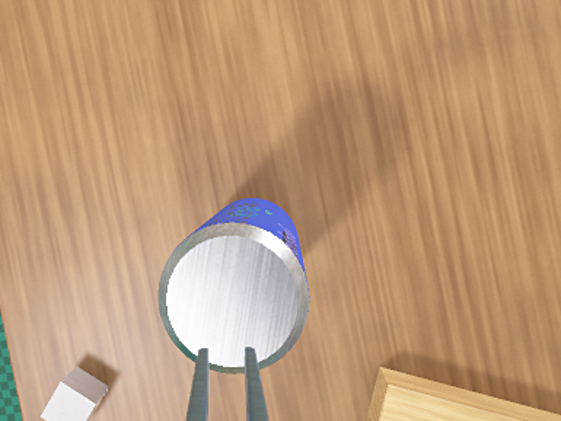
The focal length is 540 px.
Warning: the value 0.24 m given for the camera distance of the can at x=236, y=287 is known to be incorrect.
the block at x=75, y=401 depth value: 0.306 m
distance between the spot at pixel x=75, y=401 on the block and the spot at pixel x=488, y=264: 0.245 m
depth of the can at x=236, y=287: 0.187 m
